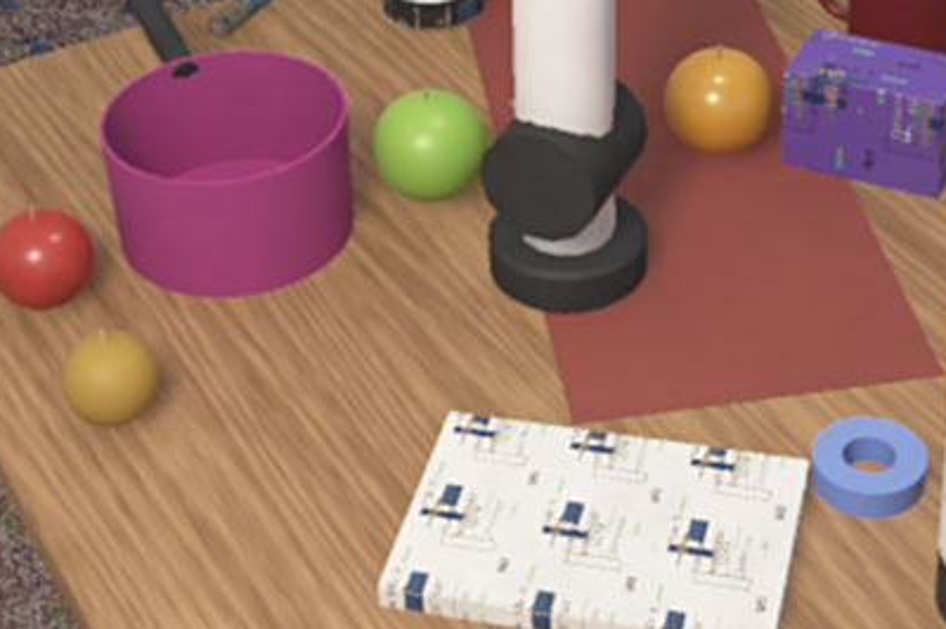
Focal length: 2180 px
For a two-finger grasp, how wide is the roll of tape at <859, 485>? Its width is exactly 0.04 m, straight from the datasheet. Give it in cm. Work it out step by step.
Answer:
Actual size = 4.0 cm (your figure)
No estimate is needed, so the answer is 4.0 cm.
